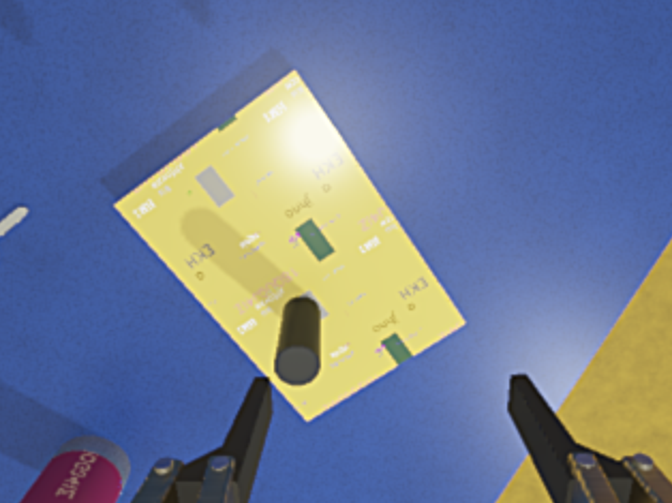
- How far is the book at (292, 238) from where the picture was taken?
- I'd say 28.6 centimetres.
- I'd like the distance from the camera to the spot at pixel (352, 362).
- 31.4 centimetres, roughly.
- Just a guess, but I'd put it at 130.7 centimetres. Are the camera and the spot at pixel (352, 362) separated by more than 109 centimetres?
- no
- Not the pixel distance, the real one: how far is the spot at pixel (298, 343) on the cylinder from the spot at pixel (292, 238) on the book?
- Roughly 7.1 centimetres in a straight line.
